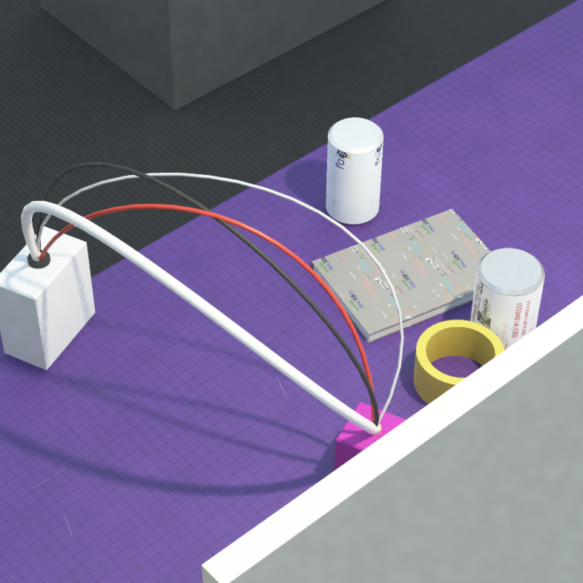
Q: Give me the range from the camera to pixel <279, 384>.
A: I'd say 6 feet.
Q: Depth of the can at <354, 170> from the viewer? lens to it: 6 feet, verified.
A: The depth is 6 feet.
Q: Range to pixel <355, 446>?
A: It's 5 feet away.
